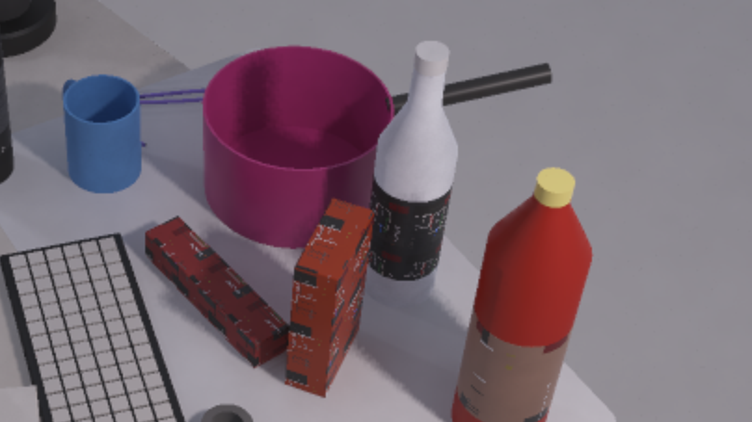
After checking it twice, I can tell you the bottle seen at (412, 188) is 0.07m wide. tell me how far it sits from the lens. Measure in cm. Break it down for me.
True span ≈ 7.0 cm, as given
Endpoints: (375, 167), (451, 180)
Apparent span = √((451 − 375)² + (180 − 167)²) = 77 px
Focal length ≈ 1530 px
Distance = focal length × true span ÷ apparent span = 1530 × 7.0 ÷ 77 = 139.1 cm
